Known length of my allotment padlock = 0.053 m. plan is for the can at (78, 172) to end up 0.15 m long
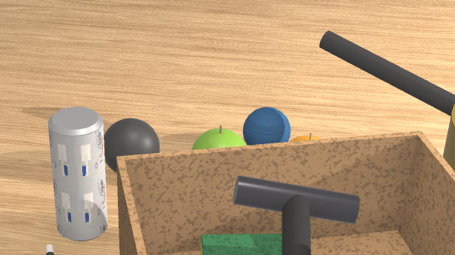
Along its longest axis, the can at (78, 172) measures 0.139 m.
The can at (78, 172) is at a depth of 0.798 m.
